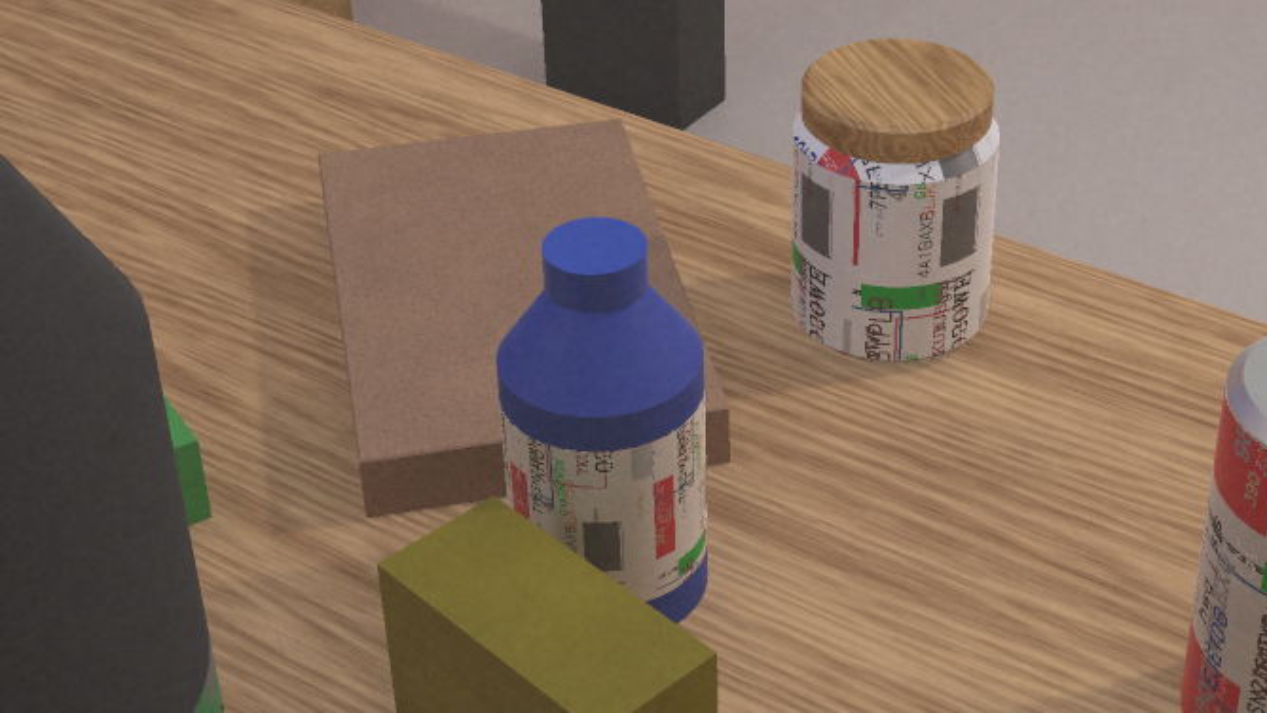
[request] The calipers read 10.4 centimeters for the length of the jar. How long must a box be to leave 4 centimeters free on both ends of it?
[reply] 18.4 centimeters.
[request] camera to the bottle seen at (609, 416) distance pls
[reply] Approximately 54.7 centimeters.
